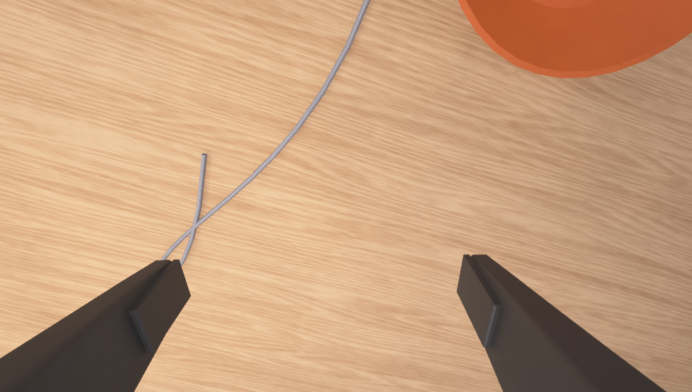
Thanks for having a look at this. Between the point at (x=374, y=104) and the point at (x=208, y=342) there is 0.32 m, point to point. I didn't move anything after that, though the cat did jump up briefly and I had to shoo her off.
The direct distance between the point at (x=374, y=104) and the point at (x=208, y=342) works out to 0.32 m.
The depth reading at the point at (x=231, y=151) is 0.238 m.
